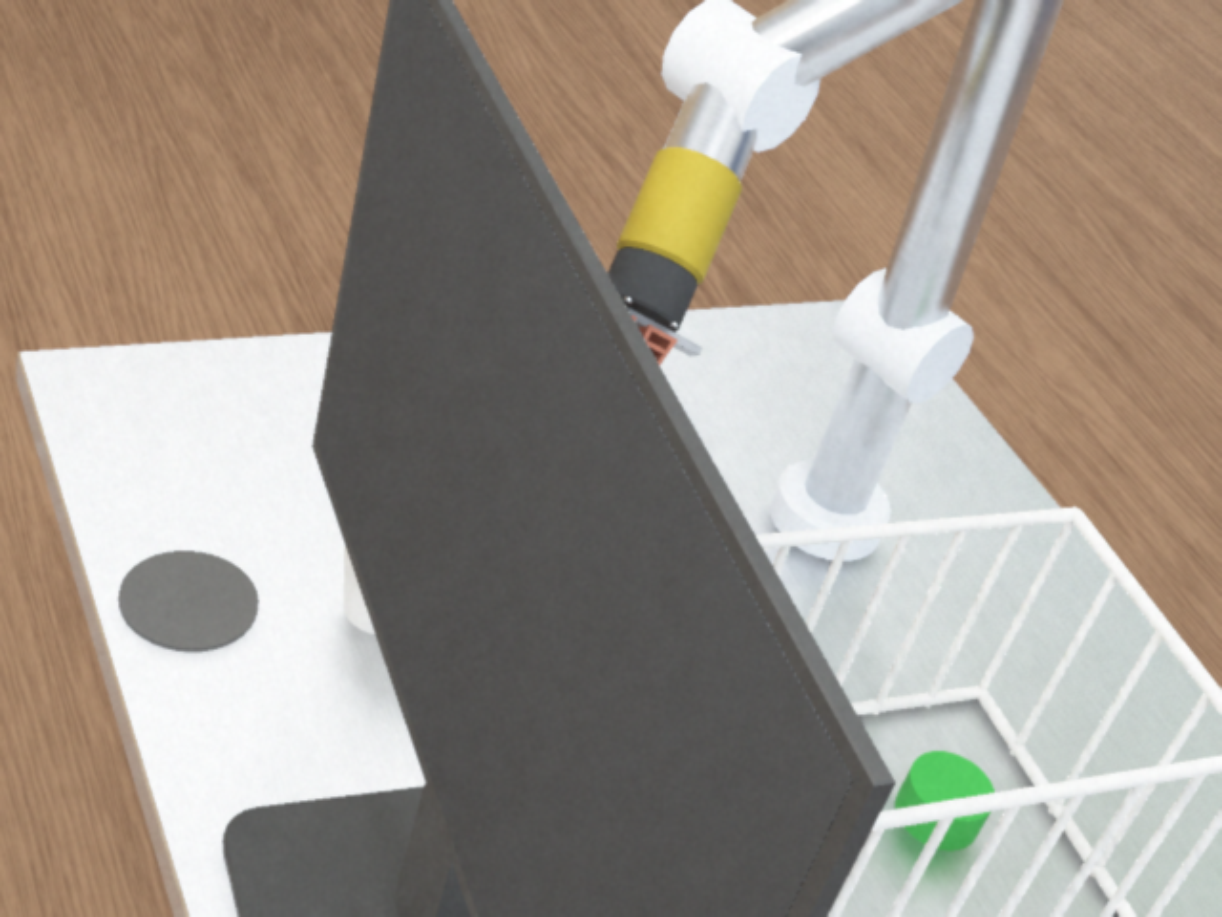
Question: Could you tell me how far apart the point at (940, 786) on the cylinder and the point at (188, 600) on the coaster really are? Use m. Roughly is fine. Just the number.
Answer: 0.5

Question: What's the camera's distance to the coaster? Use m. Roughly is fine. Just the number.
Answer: 1.2

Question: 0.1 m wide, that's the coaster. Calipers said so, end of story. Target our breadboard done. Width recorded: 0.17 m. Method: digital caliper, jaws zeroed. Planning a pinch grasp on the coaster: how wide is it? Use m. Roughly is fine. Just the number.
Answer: 0.1

